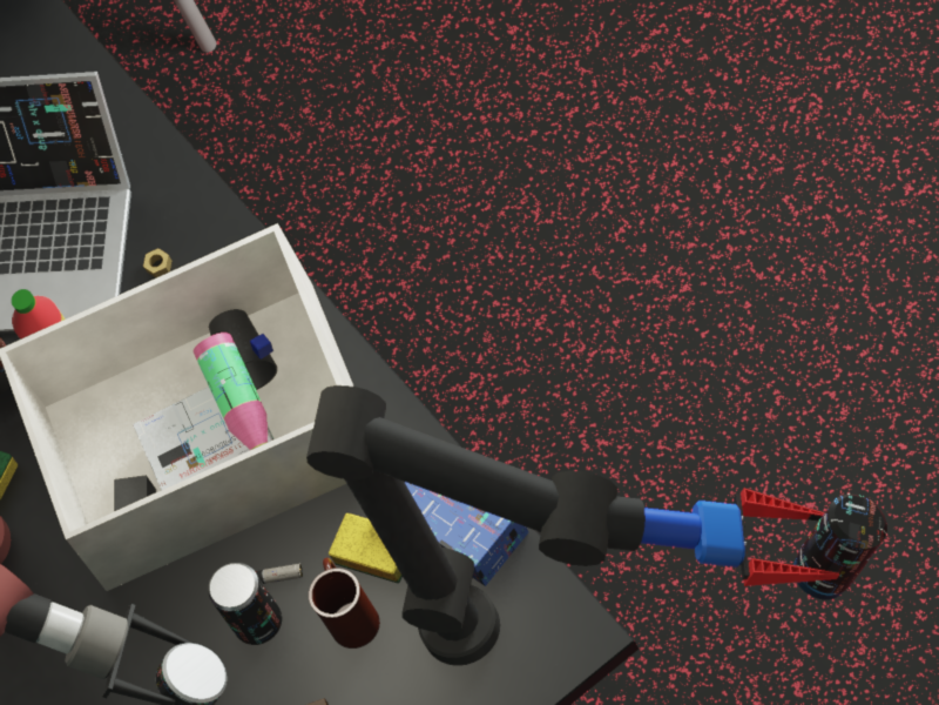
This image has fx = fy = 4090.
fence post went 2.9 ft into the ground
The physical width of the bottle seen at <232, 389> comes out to 0.2 ft.
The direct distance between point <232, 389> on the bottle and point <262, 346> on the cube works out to 0.3 ft.
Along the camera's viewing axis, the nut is 18.2 ft out.
